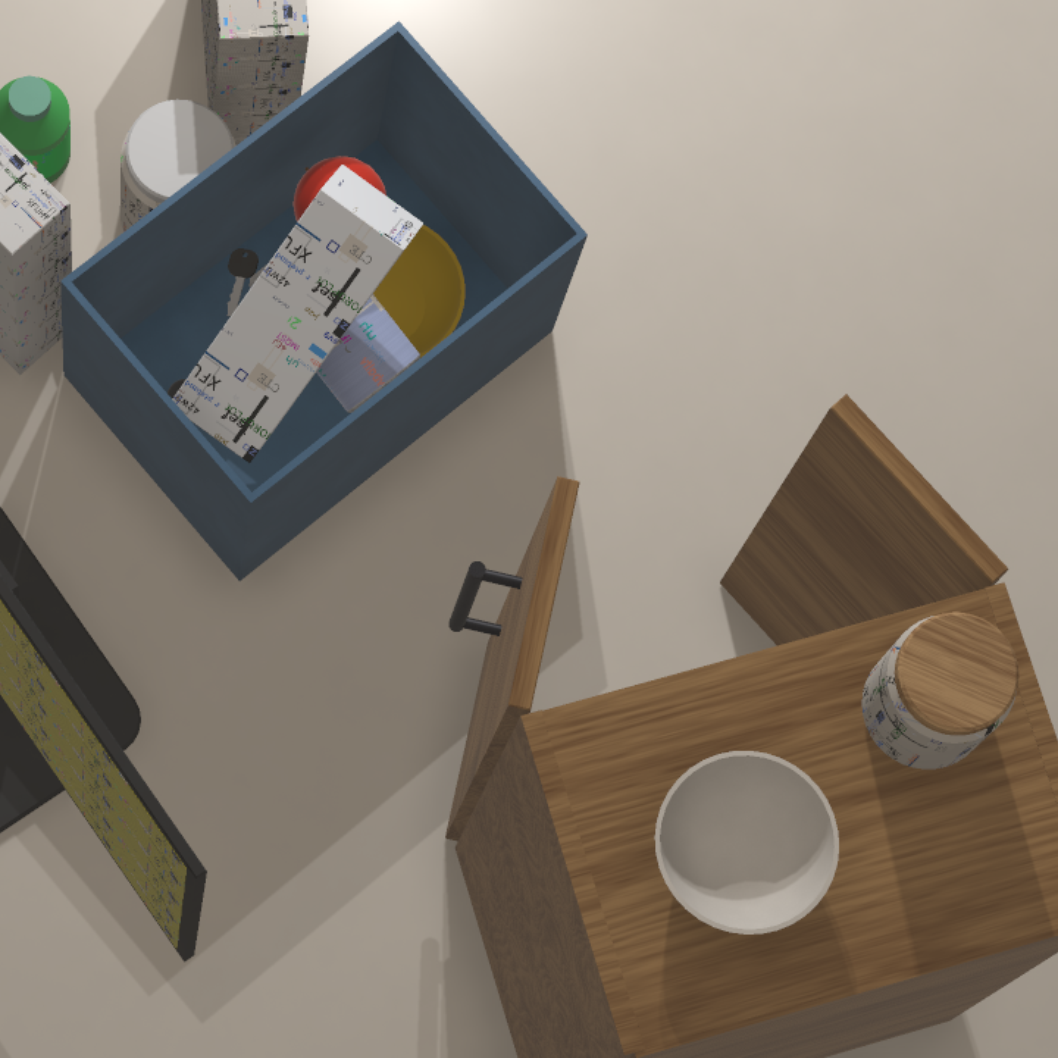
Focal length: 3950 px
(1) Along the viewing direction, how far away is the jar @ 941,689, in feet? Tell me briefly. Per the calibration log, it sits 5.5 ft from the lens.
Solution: 5.5 ft.
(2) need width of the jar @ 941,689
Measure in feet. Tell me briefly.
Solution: 0.2 ft wide.
